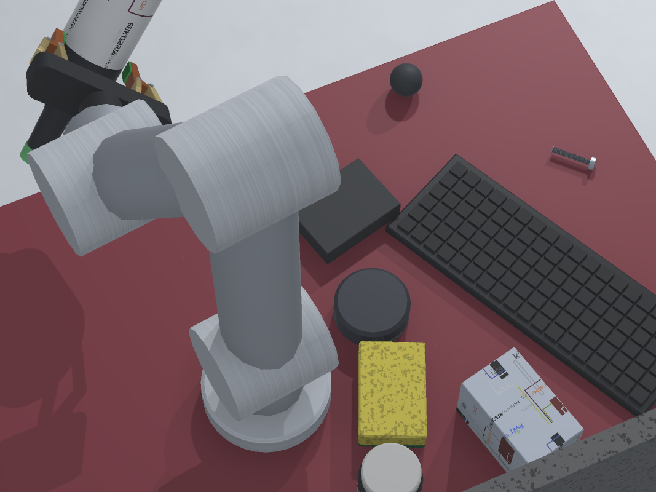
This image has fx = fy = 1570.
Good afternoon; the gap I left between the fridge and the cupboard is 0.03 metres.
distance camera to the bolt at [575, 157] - 1.85 metres
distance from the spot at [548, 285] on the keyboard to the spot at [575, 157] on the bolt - 0.18 metres
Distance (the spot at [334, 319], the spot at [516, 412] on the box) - 0.24 metres
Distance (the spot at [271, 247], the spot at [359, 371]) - 0.39 metres
